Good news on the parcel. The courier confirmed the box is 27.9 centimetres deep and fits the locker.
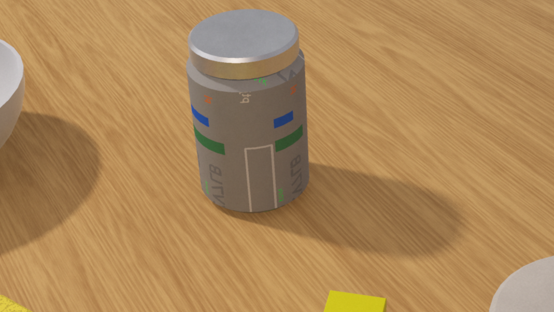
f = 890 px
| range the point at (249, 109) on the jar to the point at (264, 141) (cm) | 2.5 |
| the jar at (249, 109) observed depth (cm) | 53 |
